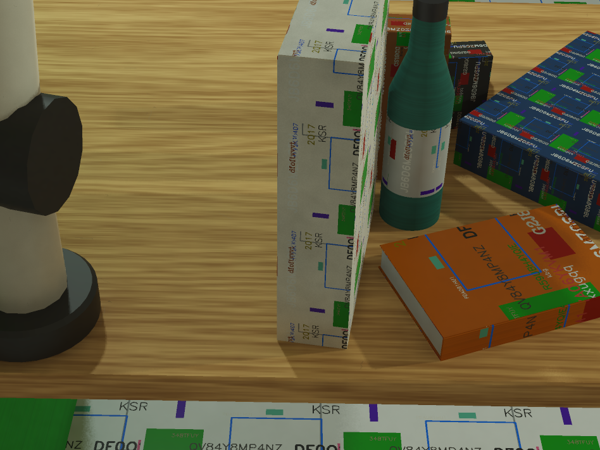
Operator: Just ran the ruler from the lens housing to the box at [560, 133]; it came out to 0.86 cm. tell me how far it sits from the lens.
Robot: About 101.7 cm, going by the photo. Is 0.86 cm a typo?
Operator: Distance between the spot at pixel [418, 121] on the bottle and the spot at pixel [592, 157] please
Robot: About 19.8 cm
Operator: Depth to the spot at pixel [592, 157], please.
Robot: About 98.4 cm
